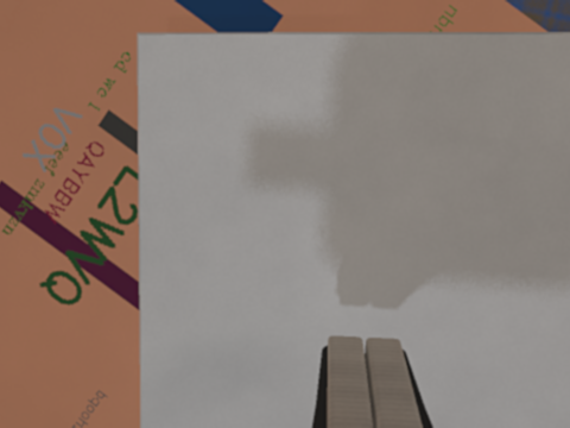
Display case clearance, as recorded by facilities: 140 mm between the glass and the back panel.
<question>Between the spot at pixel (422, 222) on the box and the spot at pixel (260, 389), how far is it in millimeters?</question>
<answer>62 mm</answer>
